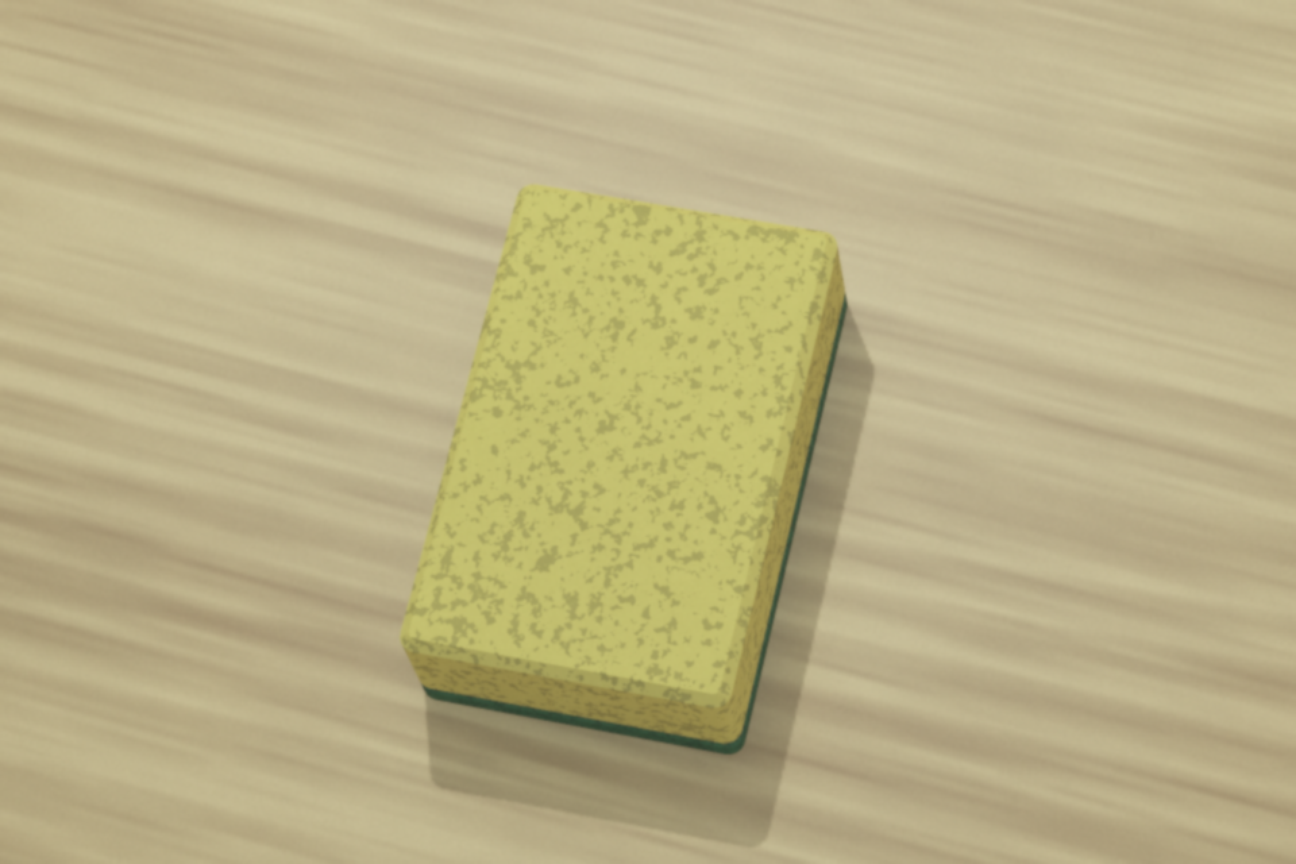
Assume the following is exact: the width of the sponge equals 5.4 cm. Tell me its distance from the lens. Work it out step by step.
Physical span = 5.4 cm, as given
Opposite edges: (456, 424), (799, 505)
Span in the image = sqrt((799 - 456)**2 + (505 - 424)**2) = 352 px
Focal length ~ 4400 px
Distance = focal length * physical span / span in the image = 4400 * 5.4 / 352 = 67.5 cm
